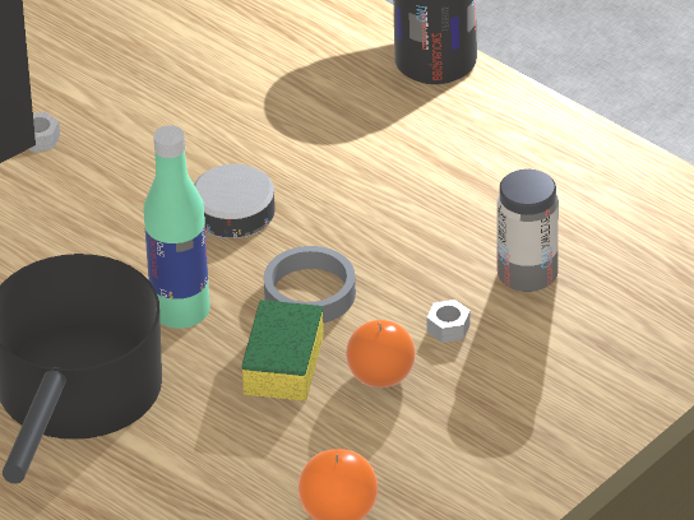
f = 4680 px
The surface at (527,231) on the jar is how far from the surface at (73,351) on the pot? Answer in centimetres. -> 47 cm
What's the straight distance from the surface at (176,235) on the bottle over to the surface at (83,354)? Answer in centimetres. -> 16 cm
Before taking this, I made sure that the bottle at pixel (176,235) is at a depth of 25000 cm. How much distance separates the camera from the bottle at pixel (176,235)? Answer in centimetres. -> It looks closer to 463 cm, so I'd double-check that 25000 cm.
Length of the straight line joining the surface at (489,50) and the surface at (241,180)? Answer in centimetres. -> 119 cm
